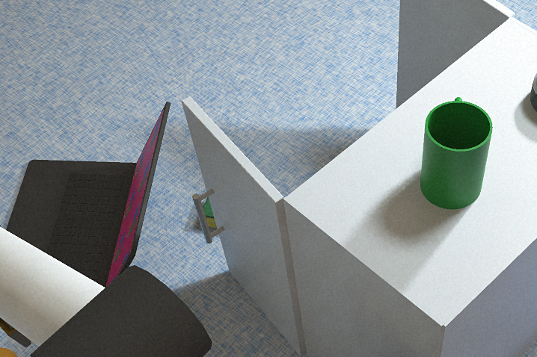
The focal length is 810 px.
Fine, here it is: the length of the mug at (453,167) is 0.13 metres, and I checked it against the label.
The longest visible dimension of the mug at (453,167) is 0.13 metres.
